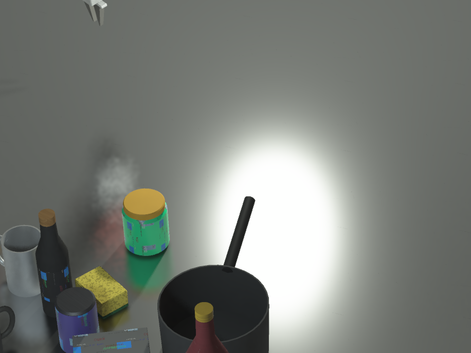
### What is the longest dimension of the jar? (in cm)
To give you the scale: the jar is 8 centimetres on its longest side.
8

